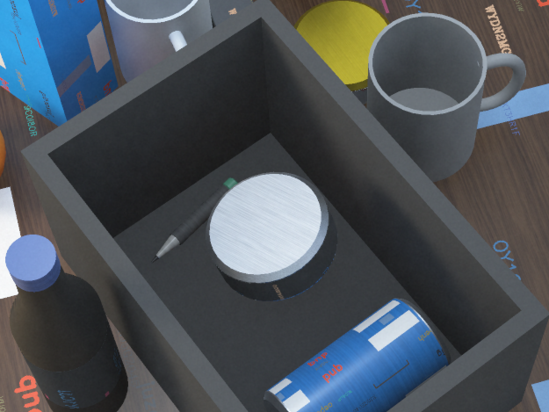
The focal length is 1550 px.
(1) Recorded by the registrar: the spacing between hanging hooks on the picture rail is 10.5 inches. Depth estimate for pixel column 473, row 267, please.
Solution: approx. 39.2 inches
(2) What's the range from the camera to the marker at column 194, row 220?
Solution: approx. 46.3 inches
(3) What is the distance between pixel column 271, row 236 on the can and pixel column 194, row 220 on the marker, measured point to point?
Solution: approx. 6.3 inches
